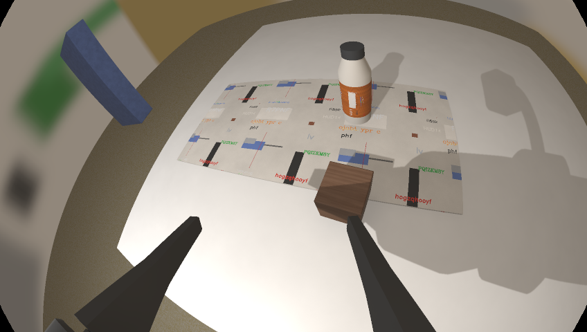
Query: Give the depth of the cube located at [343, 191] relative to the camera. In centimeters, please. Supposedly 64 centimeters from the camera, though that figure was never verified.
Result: 19.2
